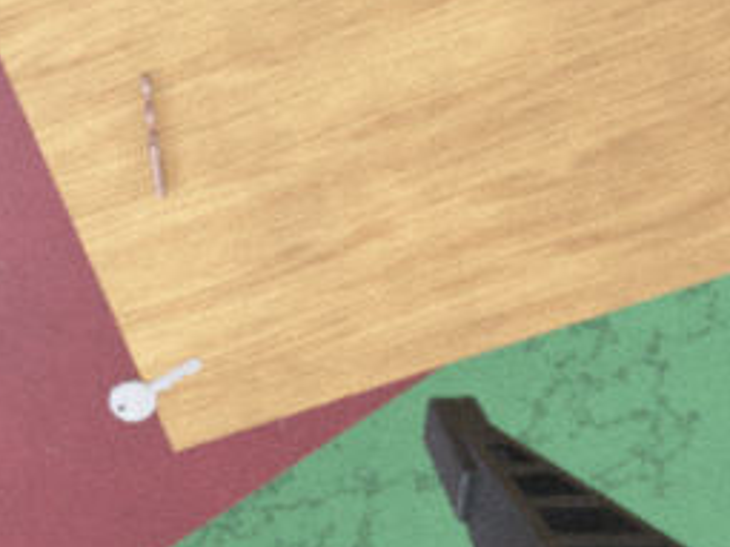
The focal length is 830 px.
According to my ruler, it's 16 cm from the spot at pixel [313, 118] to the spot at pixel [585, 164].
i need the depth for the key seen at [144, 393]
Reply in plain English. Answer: Depth: 50.2 cm.
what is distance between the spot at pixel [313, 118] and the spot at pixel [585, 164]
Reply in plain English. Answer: Straight line: 16 cm.
